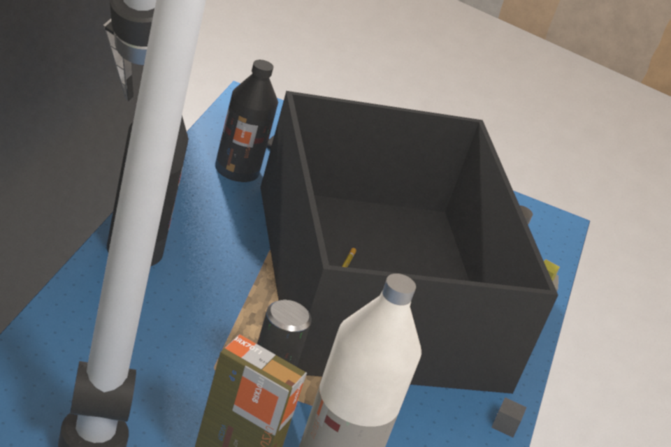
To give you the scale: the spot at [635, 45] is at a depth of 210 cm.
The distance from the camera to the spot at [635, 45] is 210 cm.
